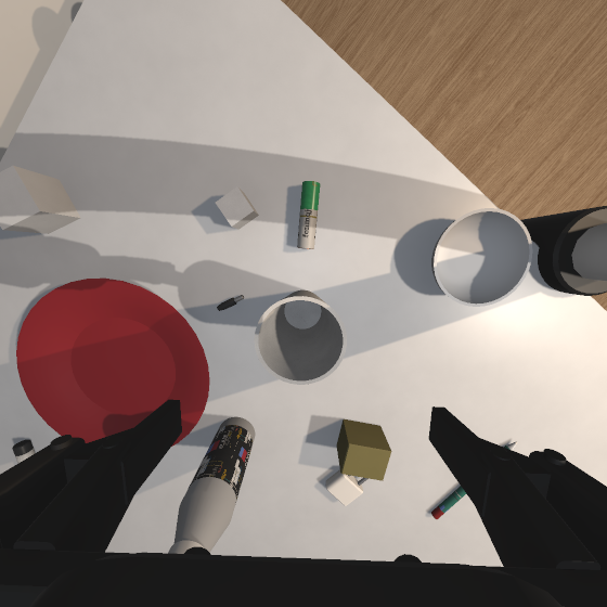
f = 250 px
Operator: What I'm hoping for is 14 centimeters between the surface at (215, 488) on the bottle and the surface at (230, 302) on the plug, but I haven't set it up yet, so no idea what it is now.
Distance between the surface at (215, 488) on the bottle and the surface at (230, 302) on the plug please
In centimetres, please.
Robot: 17 centimeters
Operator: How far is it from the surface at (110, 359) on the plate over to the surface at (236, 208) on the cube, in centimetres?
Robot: 24 centimeters
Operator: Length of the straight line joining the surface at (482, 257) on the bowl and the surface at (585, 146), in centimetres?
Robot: 134 centimeters
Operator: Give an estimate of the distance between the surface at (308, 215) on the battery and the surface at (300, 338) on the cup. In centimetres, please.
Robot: 13 centimeters
